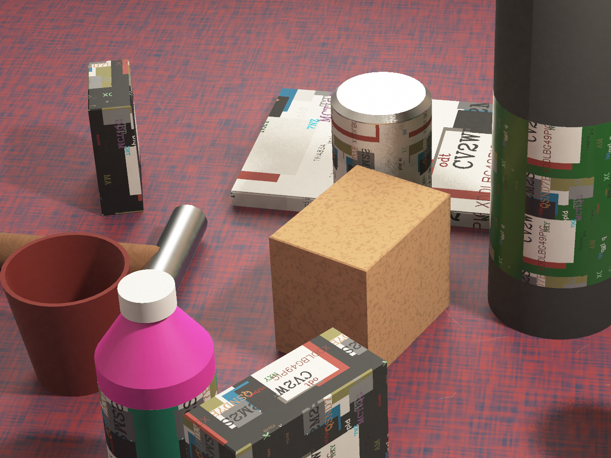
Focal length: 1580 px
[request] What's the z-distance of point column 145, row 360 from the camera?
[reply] 0.819 m.
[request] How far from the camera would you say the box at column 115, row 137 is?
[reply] 1.106 m.
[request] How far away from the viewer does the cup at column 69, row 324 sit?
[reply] 0.929 m.
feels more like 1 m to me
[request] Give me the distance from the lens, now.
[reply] 0.929 m.
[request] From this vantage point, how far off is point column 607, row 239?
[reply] 0.964 m.
